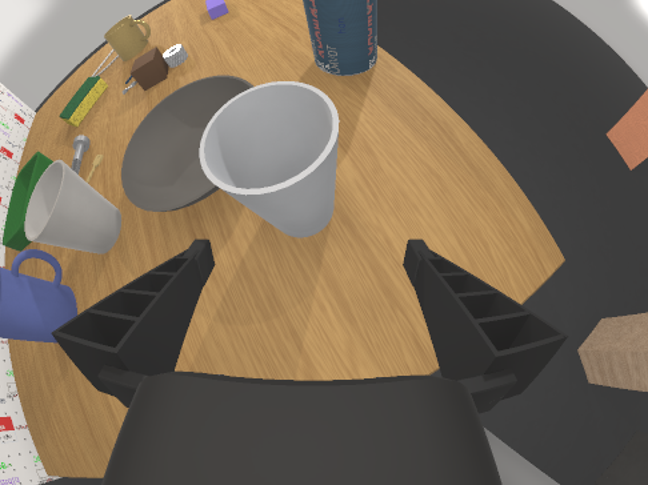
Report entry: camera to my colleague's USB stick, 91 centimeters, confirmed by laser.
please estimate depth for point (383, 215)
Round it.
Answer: about 21 centimeters
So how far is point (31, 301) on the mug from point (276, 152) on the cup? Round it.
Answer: about 30 centimeters
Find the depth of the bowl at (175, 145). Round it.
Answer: about 26 centimeters
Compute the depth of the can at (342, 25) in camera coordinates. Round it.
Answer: about 20 centimeters
